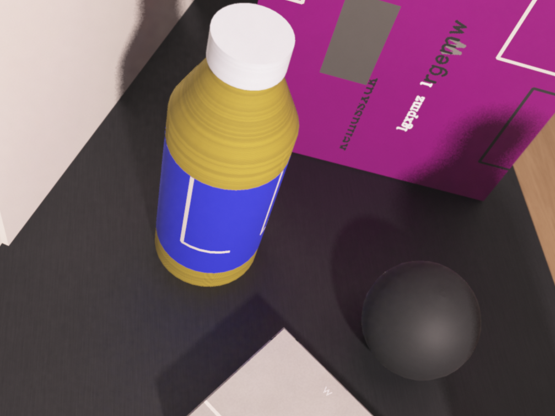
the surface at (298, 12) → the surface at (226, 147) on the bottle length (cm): 9.7
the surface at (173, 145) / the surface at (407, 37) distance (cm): 12.6
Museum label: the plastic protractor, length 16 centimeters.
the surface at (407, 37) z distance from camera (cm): 32.1
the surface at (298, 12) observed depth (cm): 32
